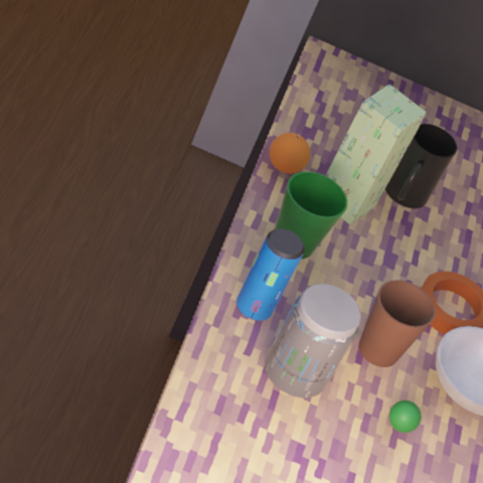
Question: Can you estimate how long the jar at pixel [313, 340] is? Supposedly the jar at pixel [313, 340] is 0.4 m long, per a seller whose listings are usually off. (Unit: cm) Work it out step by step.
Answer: Depth ~ 185.9 cm
Edge pixels: (286, 392), (341, 288)
Apparent size = sqrt((341 - 286)**2 + (392 - 288)**2) = 118 px
Focal length ~ 1450 px
Actual size = depth * apparent size / focal length = 185.9 * 118 / 1450 = 15.1 cm
